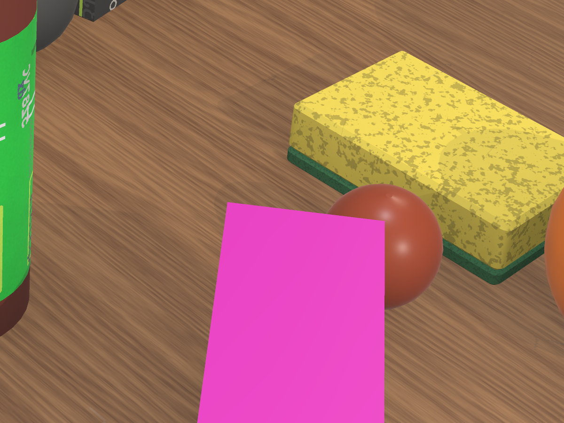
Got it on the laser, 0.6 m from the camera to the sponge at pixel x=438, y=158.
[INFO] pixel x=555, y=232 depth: 0.539 m
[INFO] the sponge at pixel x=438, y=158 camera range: 0.6 m
